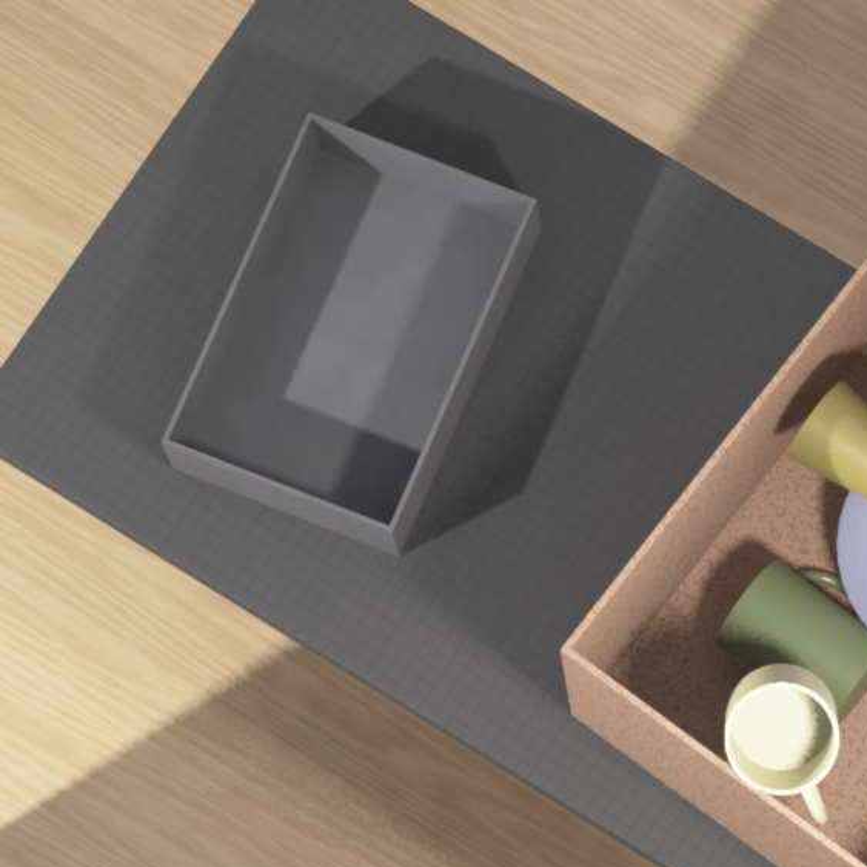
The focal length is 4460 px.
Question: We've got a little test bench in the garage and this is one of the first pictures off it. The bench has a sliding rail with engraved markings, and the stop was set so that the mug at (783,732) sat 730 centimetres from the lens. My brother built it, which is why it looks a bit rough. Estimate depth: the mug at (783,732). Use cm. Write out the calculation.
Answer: Depth = 730.0 cm, as given
Answer: 730.0 cm
